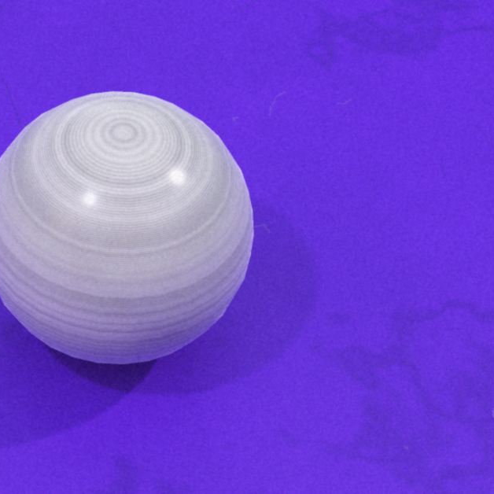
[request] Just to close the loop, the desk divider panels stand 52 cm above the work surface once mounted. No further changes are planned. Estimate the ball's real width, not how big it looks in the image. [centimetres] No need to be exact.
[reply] 6
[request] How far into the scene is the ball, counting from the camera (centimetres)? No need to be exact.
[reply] 40
